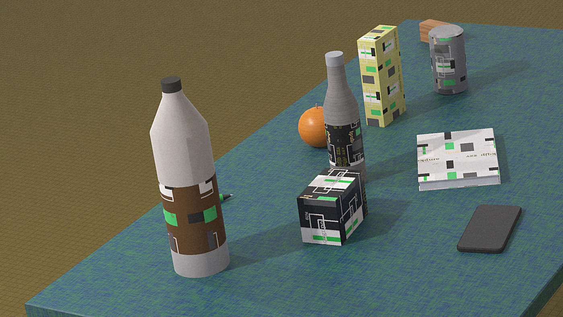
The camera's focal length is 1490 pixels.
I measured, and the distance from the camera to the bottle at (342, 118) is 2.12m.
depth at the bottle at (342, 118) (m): 2.12
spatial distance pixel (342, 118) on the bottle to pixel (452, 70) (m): 0.36
